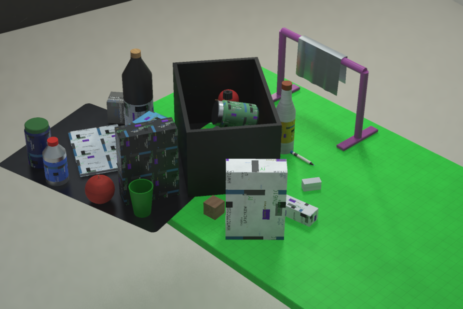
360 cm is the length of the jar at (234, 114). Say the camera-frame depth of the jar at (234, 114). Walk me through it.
360 cm can't be right, so I'll go by the picture.
Actual span ≈ 13.2 cm
Edge pixels: (211, 113), (258, 113)
Span in pixels = 258 - 211 = 47 px
Focal length ≈ 920 px
Depth = focal length * actual span / span in pixels = 920 * 13.2 / 47 = 258.4 cm
